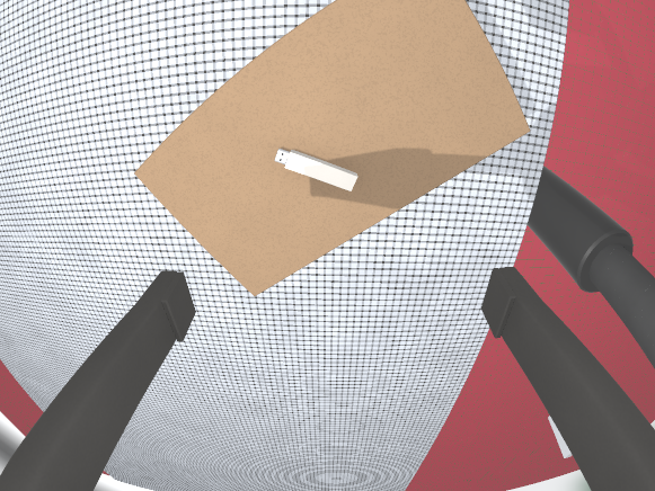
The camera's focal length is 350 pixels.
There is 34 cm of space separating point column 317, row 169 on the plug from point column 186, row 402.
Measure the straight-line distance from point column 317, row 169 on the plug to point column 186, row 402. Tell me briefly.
It's 34 cm, as stated.
